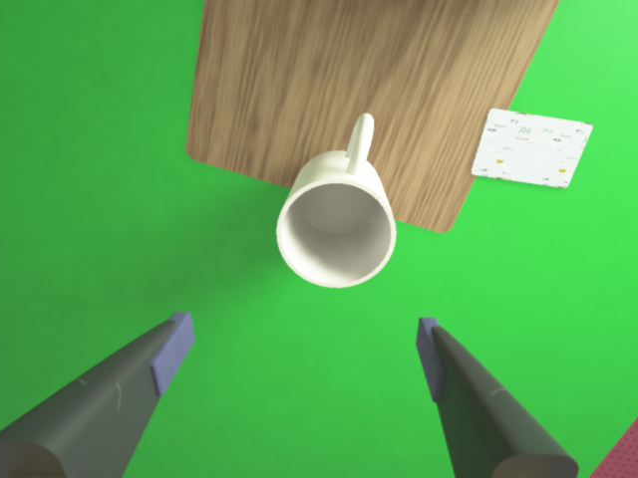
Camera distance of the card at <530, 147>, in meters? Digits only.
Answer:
0.289
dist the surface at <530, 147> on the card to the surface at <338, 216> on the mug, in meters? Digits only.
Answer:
0.171
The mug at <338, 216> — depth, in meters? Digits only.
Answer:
0.321
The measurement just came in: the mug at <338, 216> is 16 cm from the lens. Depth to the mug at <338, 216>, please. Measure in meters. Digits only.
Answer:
0.16
